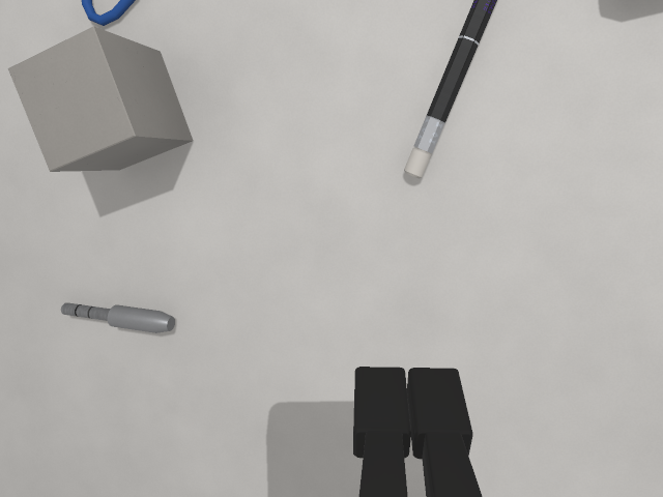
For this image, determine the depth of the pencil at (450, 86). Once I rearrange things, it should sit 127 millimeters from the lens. 188 millimeters, roughly.
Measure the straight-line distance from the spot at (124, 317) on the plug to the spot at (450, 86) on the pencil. Just about 189 millimeters.
